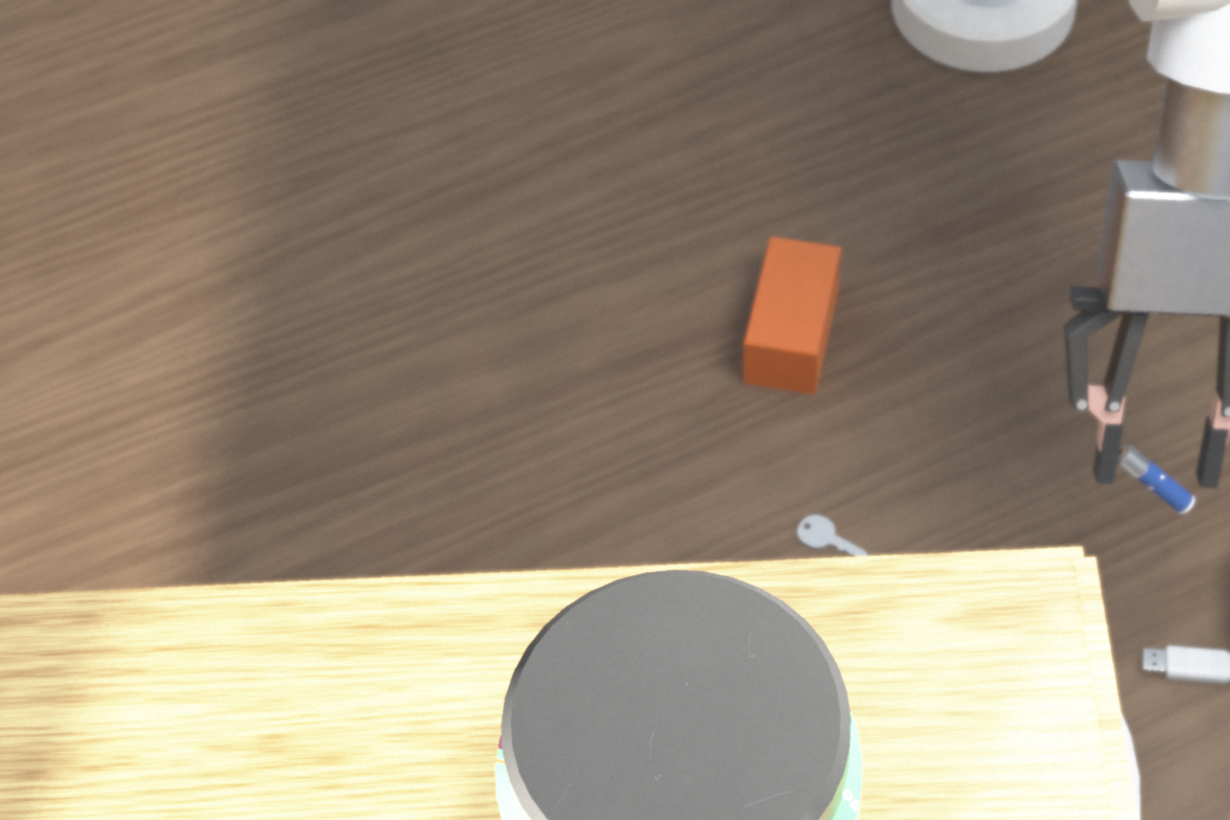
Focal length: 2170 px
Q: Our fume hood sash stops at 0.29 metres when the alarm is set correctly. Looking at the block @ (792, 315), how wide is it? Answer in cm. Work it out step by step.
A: Distance from the camera ~ 120.6 cm
Endpoints: (753, 306), (830, 323)
Size in the image = sqrt((830 - 753)**2 + (323 - 306)**2) = 79 px
Actual size = distance from the camera * size in the image / focal length = 120.6 * 79 / 2170 = 4.4 cm
